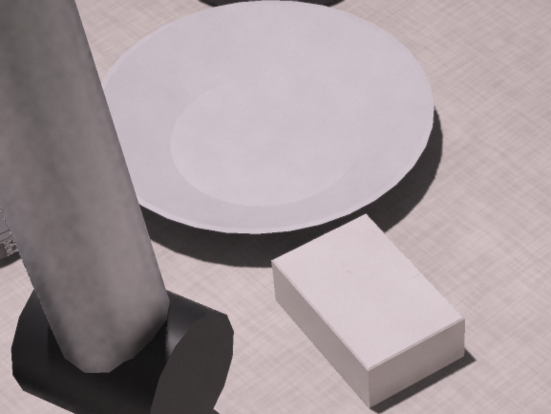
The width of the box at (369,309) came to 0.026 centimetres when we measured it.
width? I think there's been a mix-up: it looks like 5.6 centimetres, not 0.026 centimetres.
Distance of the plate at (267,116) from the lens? 85.6 centimetres
